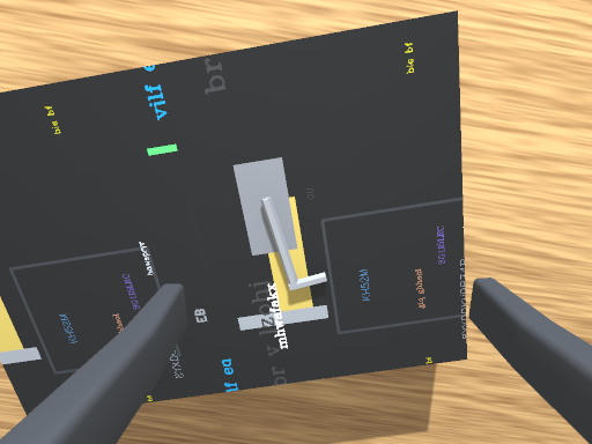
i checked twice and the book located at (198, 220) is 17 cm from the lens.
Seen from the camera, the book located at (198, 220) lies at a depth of 17 cm.
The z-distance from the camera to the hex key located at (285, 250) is 17 cm.
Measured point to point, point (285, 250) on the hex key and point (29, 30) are 16.6 cm apart.
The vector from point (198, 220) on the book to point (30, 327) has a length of 10.9 cm.
